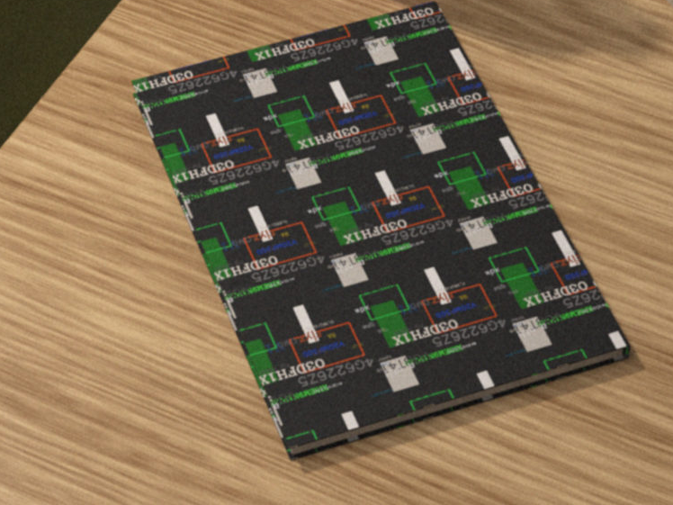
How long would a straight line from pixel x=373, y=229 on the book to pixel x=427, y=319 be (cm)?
5.3 cm
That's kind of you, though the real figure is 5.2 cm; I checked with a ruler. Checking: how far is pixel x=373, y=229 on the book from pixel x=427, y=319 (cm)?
5.2 cm
